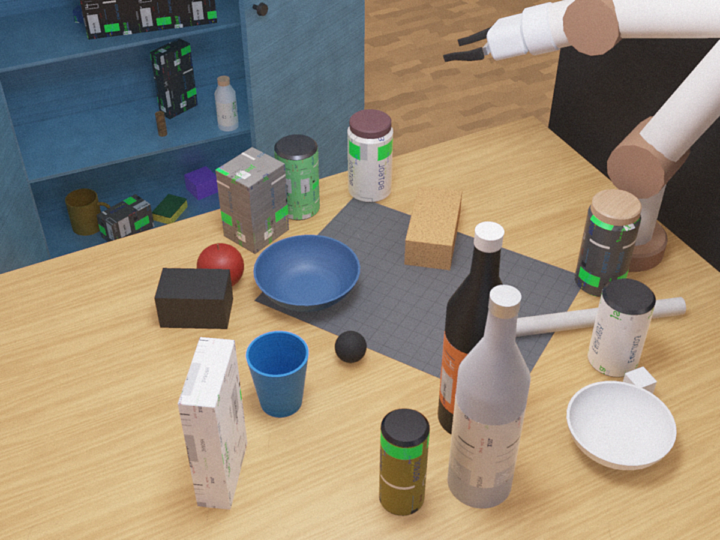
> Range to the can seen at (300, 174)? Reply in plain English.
143 cm or so.
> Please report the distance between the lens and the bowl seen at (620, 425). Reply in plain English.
About 118 cm from the camera.
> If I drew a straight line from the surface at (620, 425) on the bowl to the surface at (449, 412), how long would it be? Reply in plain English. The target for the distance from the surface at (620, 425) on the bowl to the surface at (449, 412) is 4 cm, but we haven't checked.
~22 cm
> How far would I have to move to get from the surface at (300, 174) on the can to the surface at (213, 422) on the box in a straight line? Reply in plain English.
Close to 54 cm.
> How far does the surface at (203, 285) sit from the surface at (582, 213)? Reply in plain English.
It comes to 61 cm.
